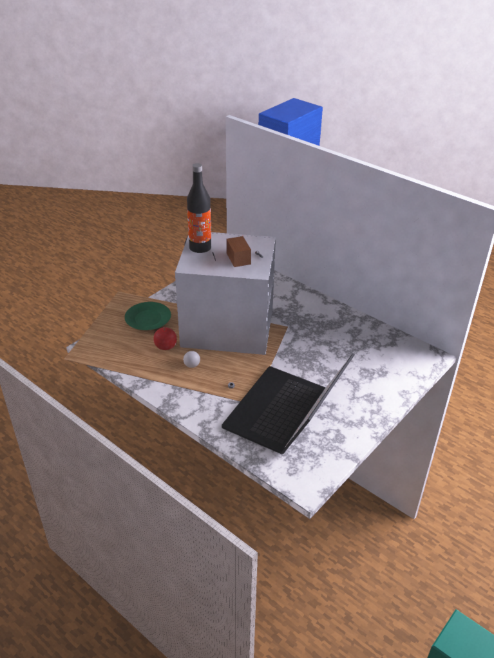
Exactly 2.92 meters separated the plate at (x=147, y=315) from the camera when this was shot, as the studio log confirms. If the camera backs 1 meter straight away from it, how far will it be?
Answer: 3.92 meters.
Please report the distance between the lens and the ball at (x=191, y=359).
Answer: Approx. 2.63 meters.
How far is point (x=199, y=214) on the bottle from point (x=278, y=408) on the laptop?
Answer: Approx. 0.78 meters.
